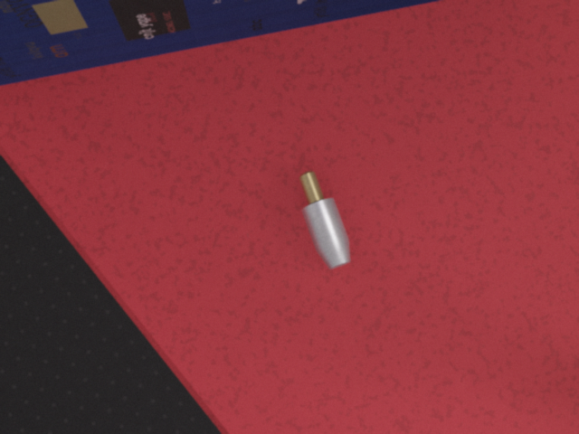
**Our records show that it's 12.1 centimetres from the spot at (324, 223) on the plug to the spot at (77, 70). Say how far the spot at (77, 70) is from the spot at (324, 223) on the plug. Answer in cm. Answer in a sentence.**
It's 12.1 centimetres, as stated.

